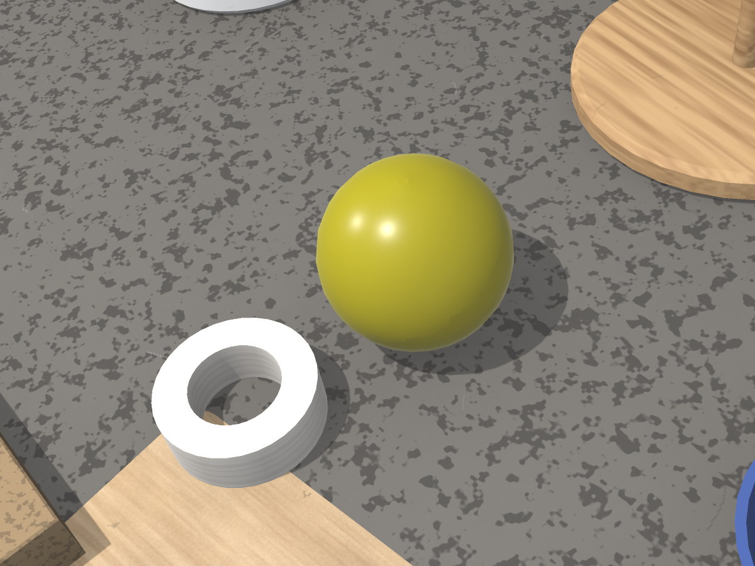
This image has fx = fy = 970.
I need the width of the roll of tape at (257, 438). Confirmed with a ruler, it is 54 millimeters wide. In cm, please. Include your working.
Actual span ≈ 5.4 cm (your figure)
No estimate is needed, so the answer is 5.4 cm.
